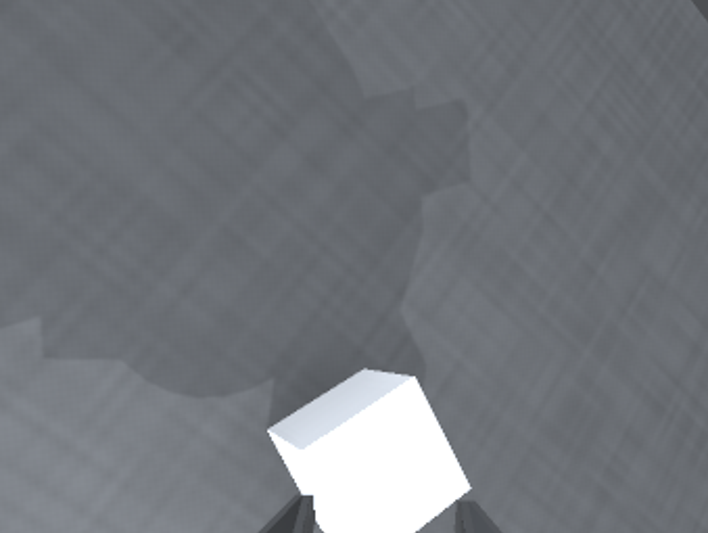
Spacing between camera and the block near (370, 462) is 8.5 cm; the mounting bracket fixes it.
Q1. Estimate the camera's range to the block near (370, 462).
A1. 8.5 cm

